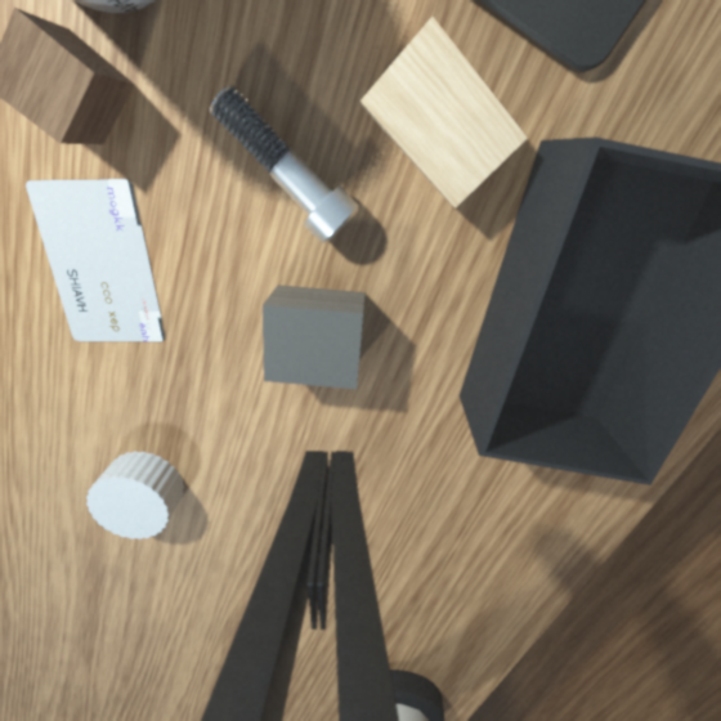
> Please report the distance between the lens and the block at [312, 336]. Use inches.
8.4 inches
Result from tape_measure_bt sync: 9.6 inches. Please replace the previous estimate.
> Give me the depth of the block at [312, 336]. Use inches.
9.6 inches
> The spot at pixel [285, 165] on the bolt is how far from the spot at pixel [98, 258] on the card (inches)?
5.3 inches
